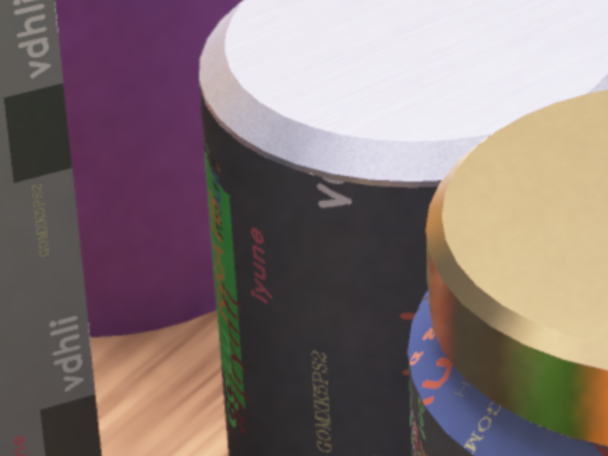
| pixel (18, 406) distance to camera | 18.2 inches. |
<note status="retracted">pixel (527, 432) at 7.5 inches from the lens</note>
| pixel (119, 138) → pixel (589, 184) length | 8.4 inches. |
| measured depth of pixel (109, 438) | 24.2 inches. |
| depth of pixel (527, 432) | 15.7 inches. |
